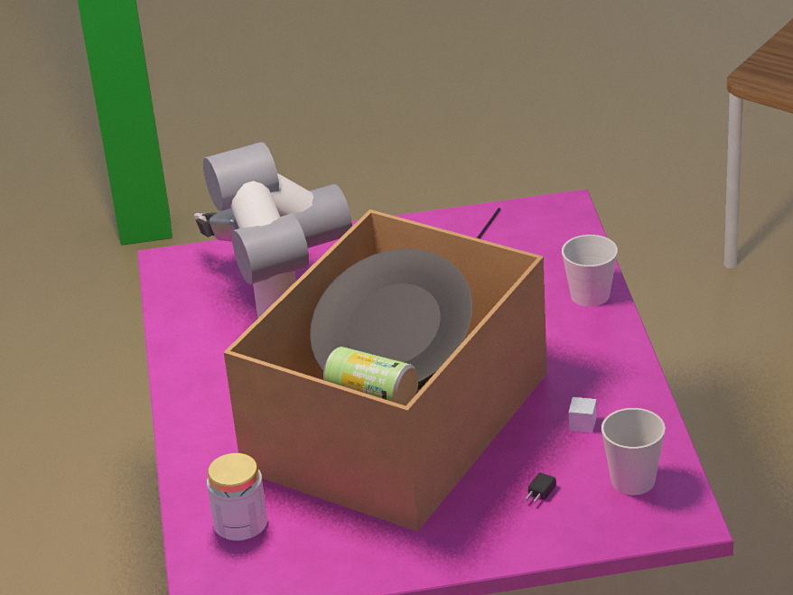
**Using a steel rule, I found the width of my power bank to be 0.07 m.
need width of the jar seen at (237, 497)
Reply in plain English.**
Just about 0.07 m.

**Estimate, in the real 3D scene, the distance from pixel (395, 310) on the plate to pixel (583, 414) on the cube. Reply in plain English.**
Somewhere around 0.32 m.

